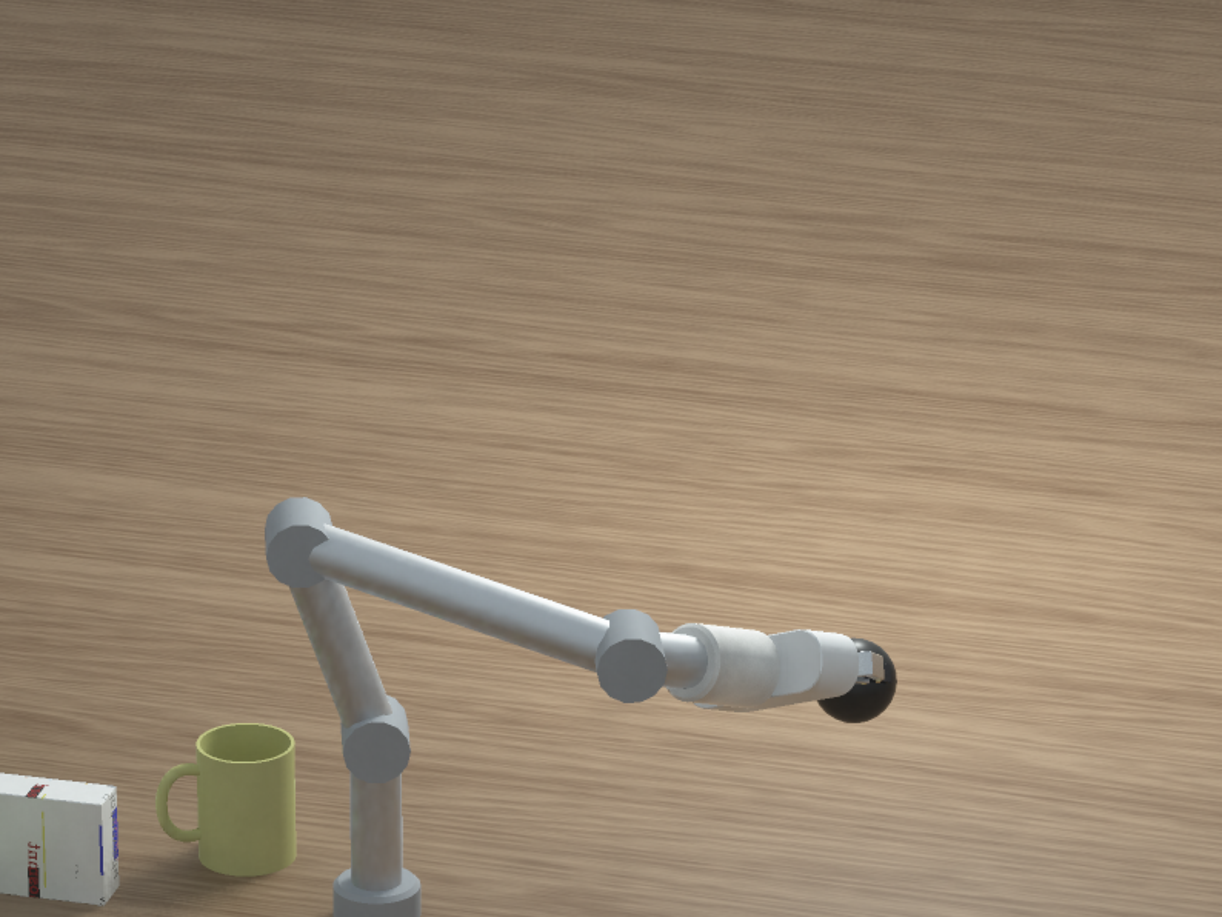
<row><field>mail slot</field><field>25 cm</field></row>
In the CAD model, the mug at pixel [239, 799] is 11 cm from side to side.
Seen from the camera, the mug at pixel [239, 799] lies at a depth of 474 cm.
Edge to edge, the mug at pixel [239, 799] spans 11 cm.
